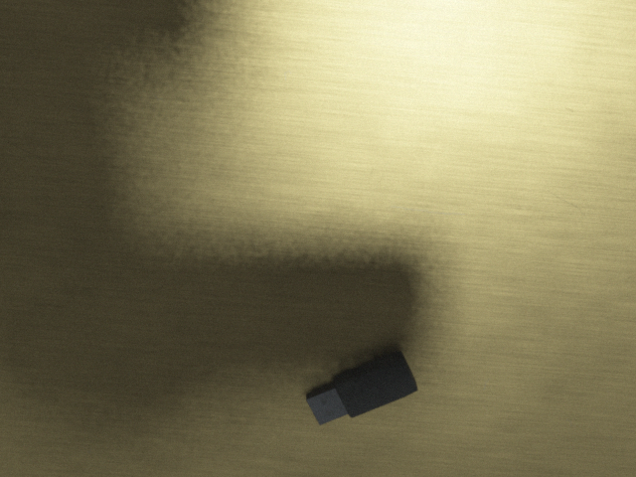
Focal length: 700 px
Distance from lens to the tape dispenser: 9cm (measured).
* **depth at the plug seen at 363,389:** 25cm
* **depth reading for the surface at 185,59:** 22cm
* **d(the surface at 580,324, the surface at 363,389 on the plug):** 8cm
